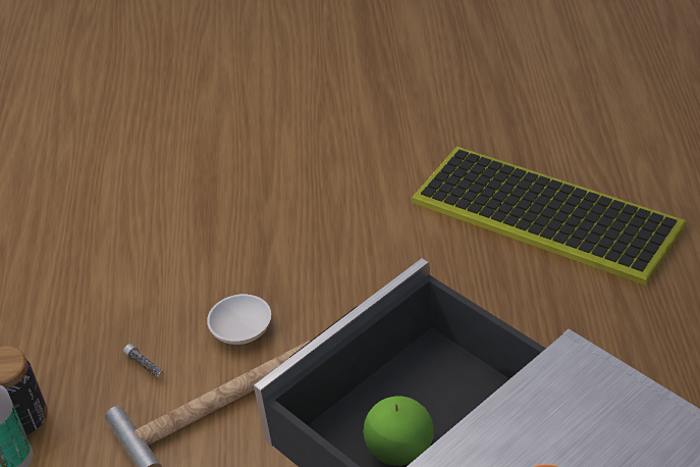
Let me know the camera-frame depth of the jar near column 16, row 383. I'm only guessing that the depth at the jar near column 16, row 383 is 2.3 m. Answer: Roughly 1.56 m.
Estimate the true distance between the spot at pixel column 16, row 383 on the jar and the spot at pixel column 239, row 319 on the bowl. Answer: They're about 0.32 m apart.
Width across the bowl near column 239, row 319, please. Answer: I'd say 0.08 m.
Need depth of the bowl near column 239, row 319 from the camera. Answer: I'd estimate 1.72 m.
